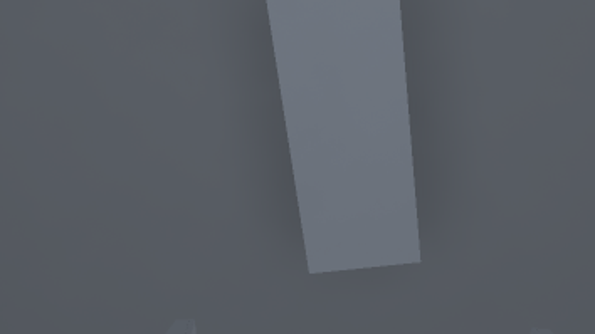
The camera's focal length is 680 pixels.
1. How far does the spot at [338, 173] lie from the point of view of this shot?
31.9cm
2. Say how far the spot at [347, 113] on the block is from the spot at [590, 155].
13.3cm
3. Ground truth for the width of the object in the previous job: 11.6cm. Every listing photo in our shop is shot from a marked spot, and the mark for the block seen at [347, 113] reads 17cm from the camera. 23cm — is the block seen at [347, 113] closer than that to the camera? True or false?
true
